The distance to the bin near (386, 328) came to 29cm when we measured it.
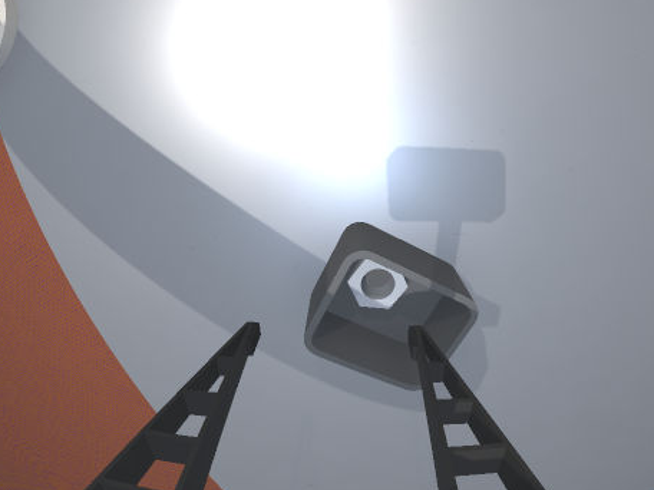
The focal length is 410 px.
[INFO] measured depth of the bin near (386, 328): 29cm
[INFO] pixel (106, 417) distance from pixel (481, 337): 121.2cm
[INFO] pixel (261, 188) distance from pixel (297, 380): 15.4cm
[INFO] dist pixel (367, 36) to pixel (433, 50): 4.1cm
